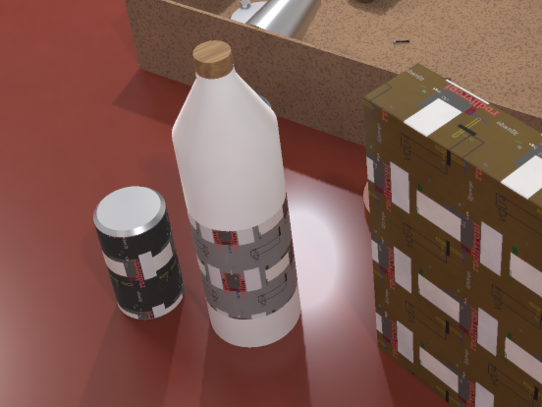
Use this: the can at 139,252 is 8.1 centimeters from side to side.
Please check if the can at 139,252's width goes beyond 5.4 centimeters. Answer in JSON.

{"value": true}

